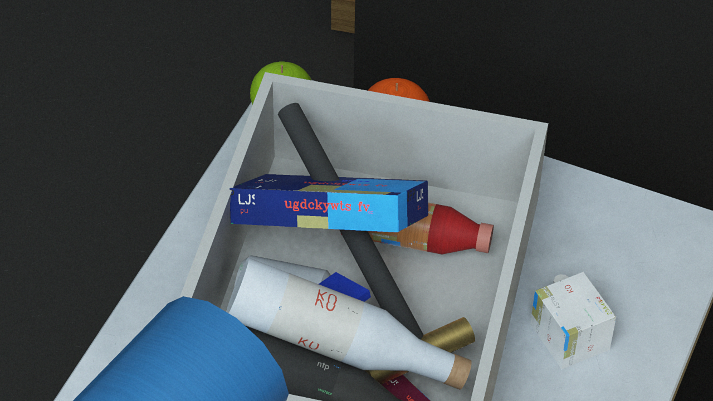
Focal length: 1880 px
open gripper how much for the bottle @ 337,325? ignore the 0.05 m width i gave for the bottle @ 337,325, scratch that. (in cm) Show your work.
Distance ≈ 174.2 cm
Endpoints: (340, 361), (362, 301)
Apparent span = sqrt((362 - 340)^2 + (361 - 301)^2) = 64 px
Real span = distance * apparent span / focal length = 174.2 * 64 / 1880 = 5.9 cm
